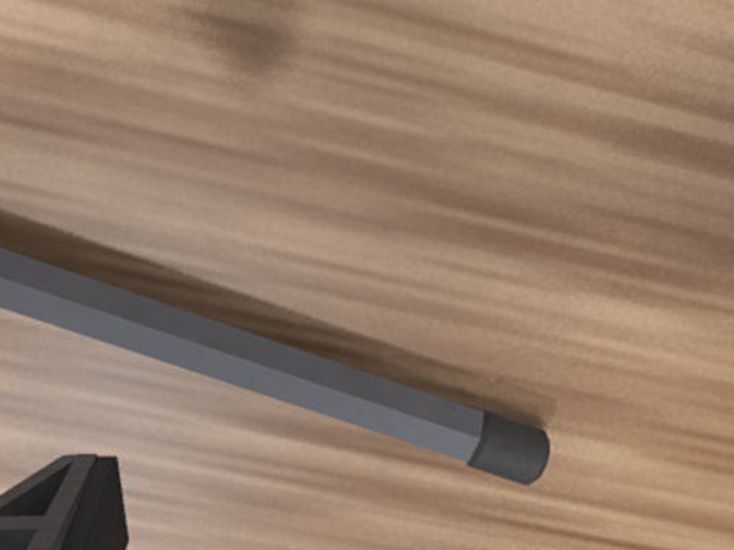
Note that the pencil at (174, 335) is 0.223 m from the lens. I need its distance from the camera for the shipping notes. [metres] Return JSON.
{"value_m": 0.223}

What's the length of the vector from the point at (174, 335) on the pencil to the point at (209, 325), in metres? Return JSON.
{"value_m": 0.007}

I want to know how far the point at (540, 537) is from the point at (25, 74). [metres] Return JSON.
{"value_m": 0.14}

